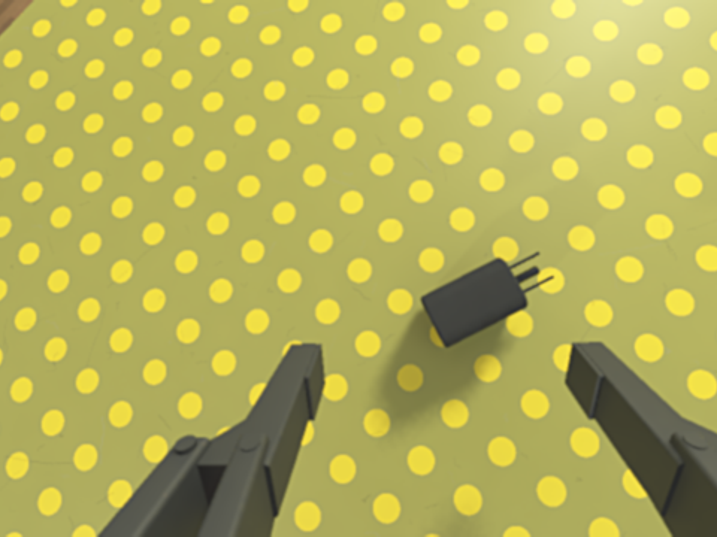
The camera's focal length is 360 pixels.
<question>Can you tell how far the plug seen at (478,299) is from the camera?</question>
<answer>15.2 centimetres</answer>
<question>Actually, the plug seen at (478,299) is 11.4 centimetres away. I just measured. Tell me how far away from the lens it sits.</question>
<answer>11.4 centimetres</answer>
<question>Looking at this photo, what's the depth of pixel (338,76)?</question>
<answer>16.7 centimetres</answer>
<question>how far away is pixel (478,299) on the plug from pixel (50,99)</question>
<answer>22.9 centimetres</answer>
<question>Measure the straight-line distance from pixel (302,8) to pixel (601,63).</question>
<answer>14.1 centimetres</answer>
